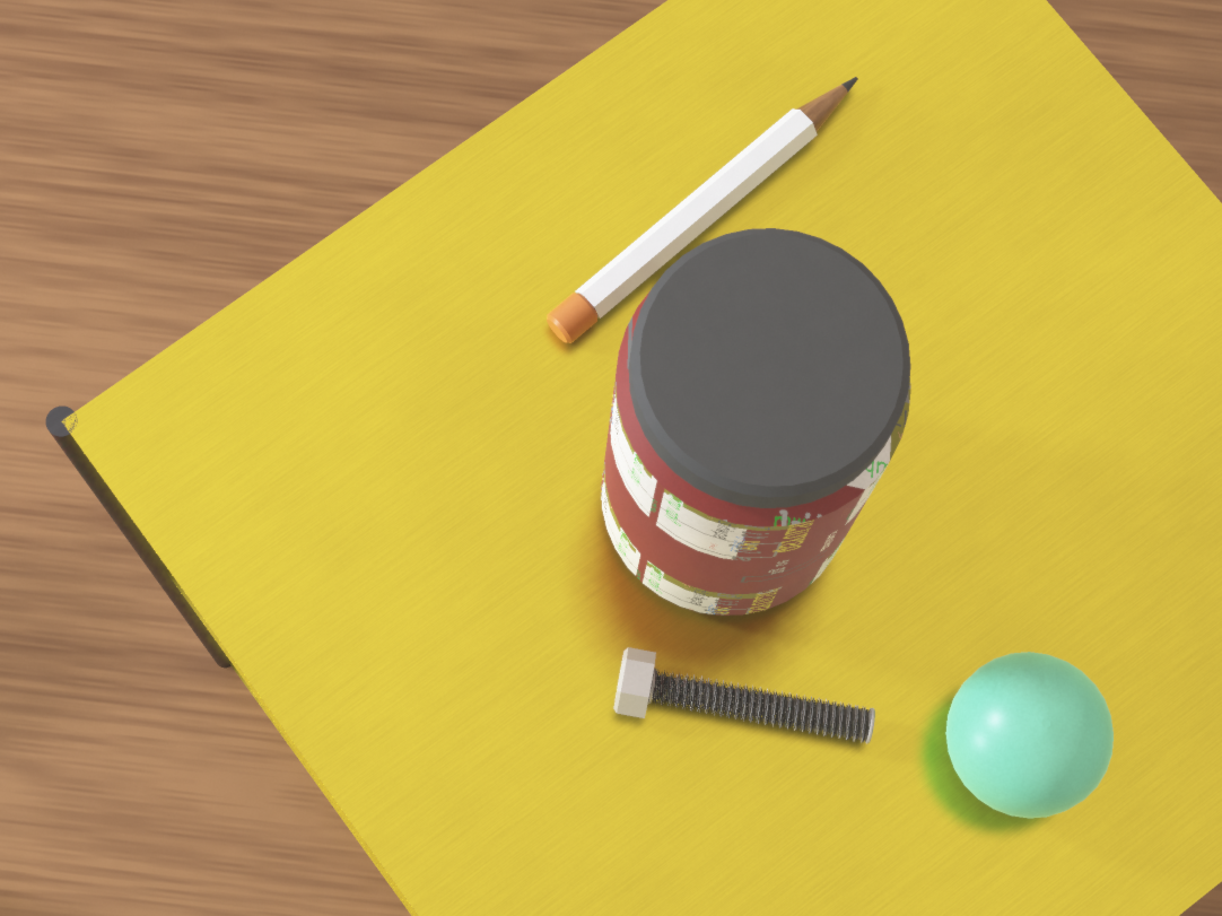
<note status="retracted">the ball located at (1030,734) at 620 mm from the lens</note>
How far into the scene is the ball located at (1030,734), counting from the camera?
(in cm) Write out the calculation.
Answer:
Actual size: about 4.2 cm
Opposite edges: (971, 676), (1089, 794)
Size in the image = sqrt((1089 - 971)^2 + (794 - 676)^2) = 167 px
Focal length: about 2510 px
Distance = focal length * actual size / size in the image = 2510 * 4.2 / 167 = 63.1 cm
